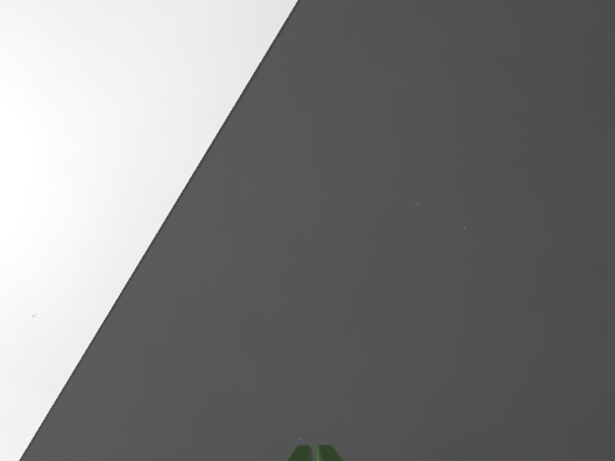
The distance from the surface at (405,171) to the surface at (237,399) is 0.091 m.
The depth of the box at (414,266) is 0.181 m.
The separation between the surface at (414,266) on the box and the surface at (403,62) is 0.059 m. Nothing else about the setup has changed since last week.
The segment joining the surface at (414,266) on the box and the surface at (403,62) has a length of 0.059 m.
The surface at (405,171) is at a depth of 0.173 m.
